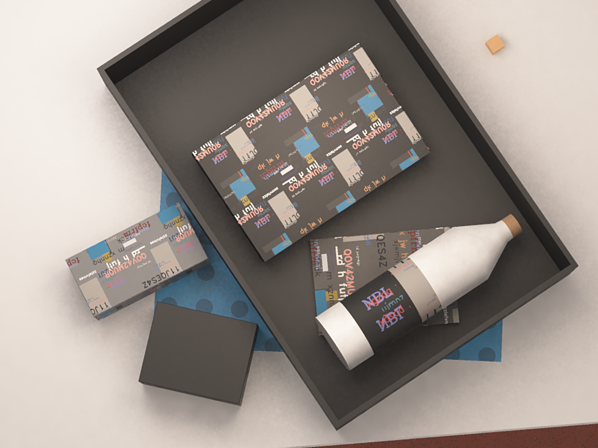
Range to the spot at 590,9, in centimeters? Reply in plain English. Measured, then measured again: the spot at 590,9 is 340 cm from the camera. That's 340 cm.
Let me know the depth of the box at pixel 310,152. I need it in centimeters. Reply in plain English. 330 cm from the camera.
